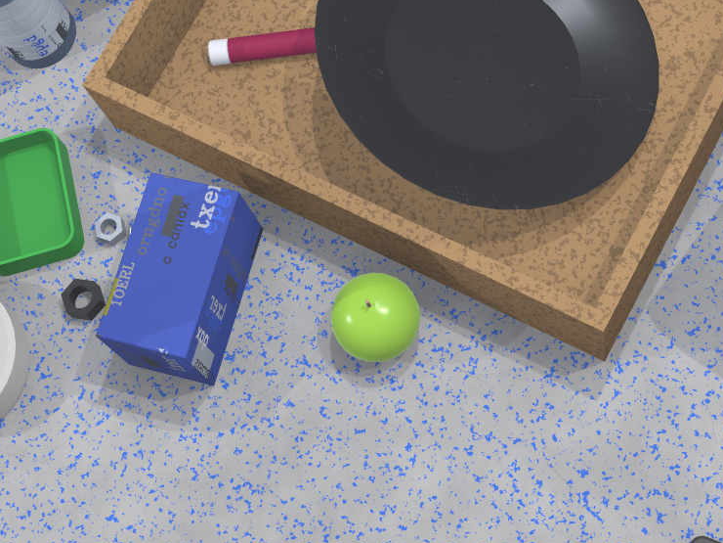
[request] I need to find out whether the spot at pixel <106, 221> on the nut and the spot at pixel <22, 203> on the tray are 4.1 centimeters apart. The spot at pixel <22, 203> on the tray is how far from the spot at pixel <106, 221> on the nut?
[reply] about 6.9 centimeters
